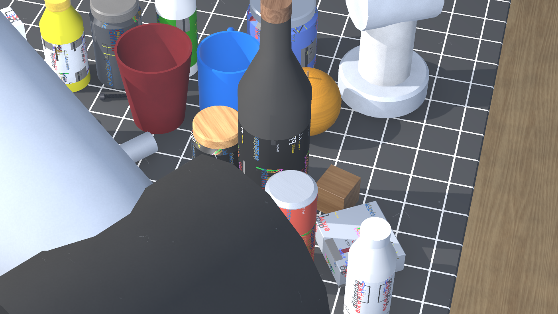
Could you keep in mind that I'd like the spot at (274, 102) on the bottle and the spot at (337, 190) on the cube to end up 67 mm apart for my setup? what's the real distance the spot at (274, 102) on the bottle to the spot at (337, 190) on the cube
It comes to 178 mm.
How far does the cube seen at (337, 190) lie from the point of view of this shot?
Estimated at 1268 mm.
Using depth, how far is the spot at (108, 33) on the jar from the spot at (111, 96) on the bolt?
It's about 90 mm.
